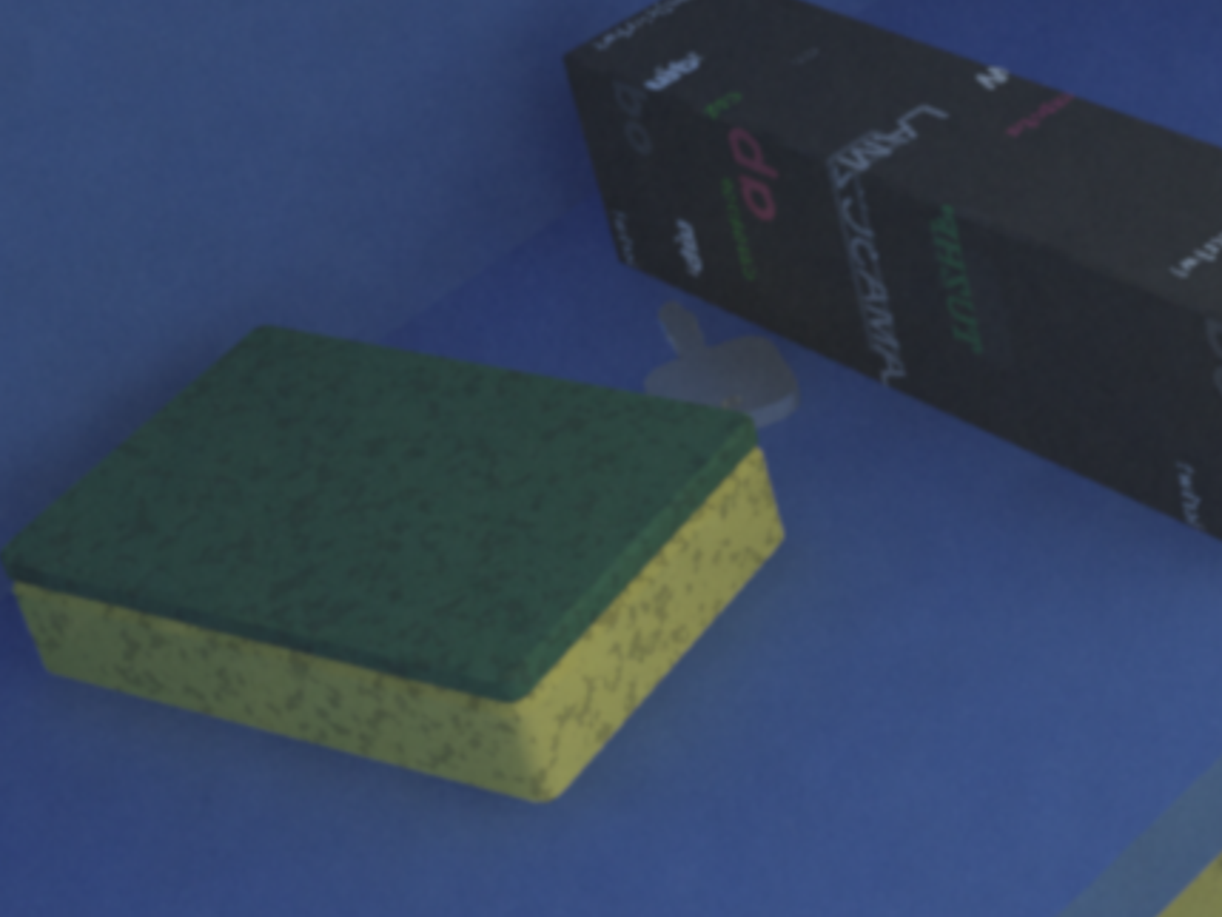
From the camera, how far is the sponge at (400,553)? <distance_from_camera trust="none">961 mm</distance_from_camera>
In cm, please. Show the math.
Actual size ~ 11.7 cm
Edges: (57, 499), (710, 619)
Apparent size = sqrt((710 - 57)**2 + (619 - 499)**2) = 664 px
Focal length ~ 3270 px
Depth = focal length * actual size / apparent size = 3270 * 11.7 / 664 = 57.6 cm
